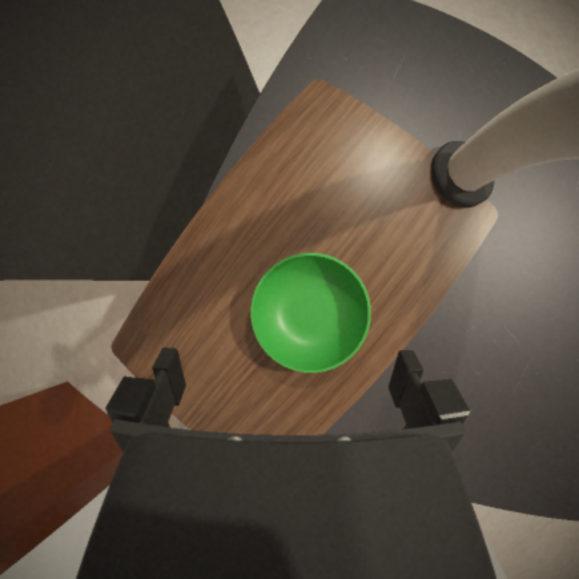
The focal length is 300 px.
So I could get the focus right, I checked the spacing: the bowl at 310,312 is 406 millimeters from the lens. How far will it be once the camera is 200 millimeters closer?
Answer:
Going by the figure you gave, it's 206 millimeters.
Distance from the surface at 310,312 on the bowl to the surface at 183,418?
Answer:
It comes to 273 millimeters.
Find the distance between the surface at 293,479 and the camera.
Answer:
The camera is 77 millimeters from the surface at 293,479.
